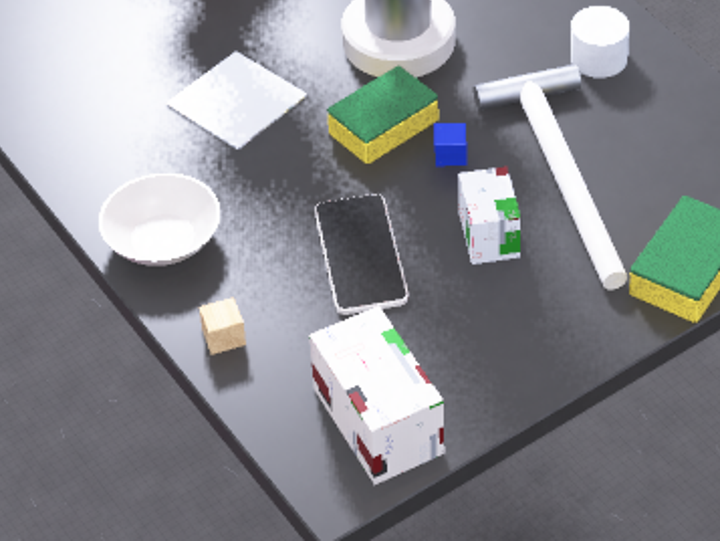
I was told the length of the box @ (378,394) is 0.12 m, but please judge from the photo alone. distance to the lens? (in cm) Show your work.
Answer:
Real size ≈ 14.4 cm
Edges: (335, 326), (421, 462)
Size in pixels = √((421 − 335)² + (462 − 326)²) = 161 px
Focal length ≈ 2270 px
Distance = focal length × real size / size in pixels = 2270 × 14.4 / 161 = 203.0 cm
